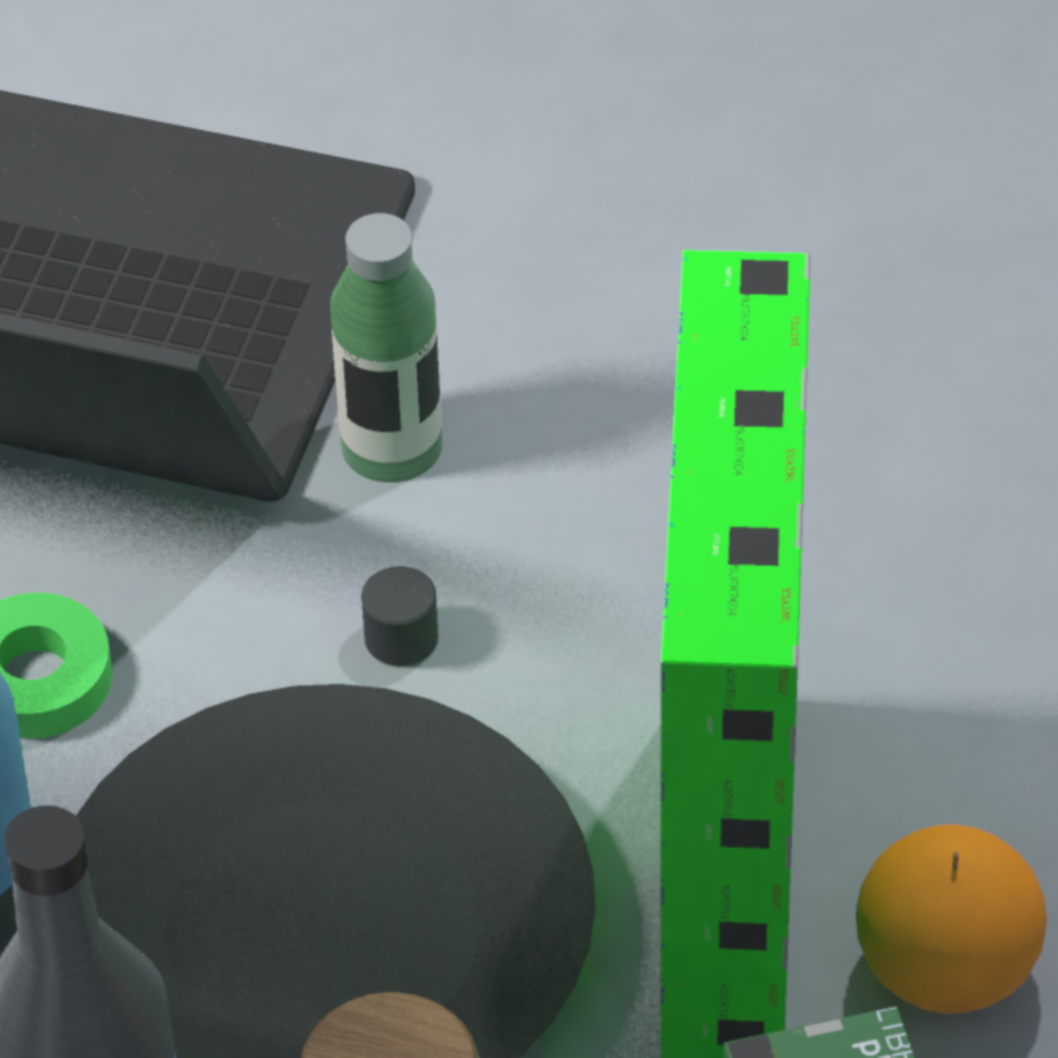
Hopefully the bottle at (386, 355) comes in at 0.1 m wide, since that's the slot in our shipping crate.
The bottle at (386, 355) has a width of 0.05 m.
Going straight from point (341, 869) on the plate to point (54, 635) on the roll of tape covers 0.19 m.
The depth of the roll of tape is 2.28 m.
